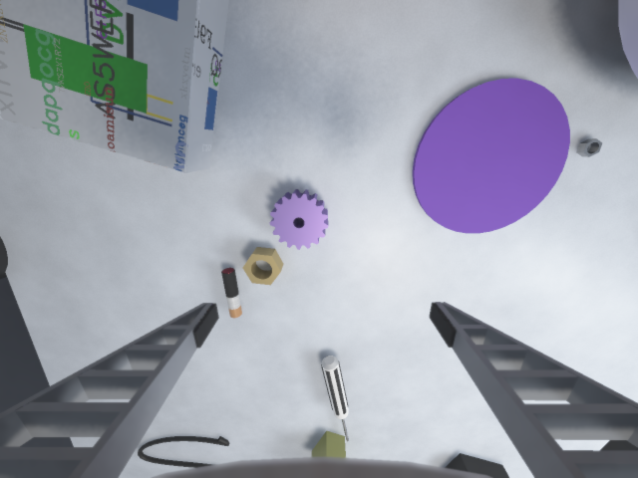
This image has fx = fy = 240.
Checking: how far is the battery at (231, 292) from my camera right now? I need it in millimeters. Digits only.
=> 194
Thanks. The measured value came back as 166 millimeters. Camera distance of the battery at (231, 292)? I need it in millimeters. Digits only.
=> 166
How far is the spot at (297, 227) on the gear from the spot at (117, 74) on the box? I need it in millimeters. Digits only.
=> 107
